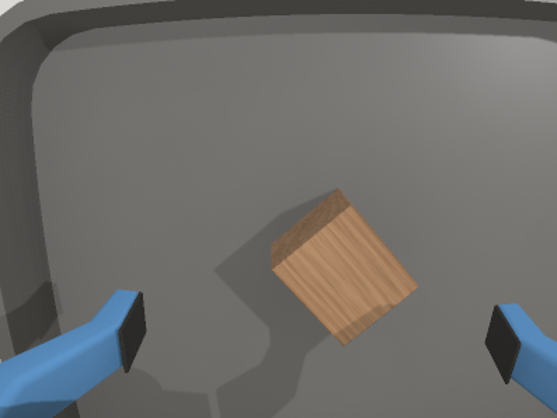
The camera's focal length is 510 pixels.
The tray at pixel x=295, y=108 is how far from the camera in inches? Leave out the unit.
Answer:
7.4
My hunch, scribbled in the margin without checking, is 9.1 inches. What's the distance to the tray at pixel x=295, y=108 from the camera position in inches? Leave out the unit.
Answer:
7.4
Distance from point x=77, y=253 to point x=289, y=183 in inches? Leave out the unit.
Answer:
3.6
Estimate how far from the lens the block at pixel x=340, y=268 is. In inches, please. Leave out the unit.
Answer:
6.7
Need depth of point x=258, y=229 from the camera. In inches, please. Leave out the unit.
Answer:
7.8
